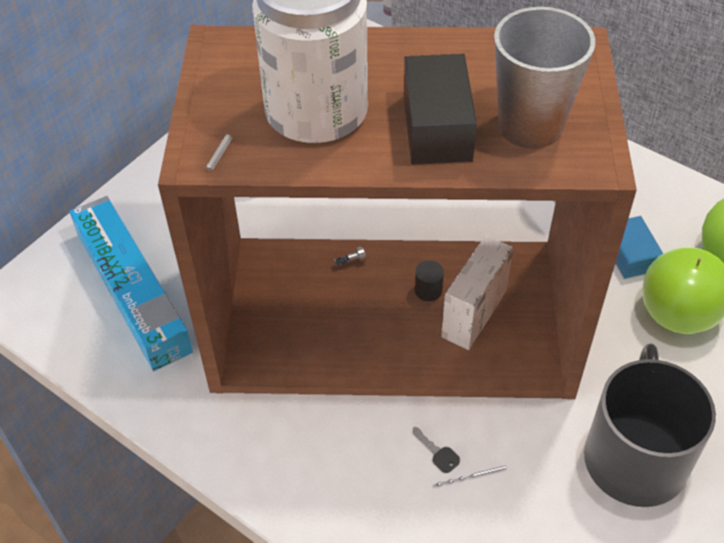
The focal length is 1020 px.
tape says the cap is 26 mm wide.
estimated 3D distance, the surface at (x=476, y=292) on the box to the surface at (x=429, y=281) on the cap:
71 mm
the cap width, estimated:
26 mm
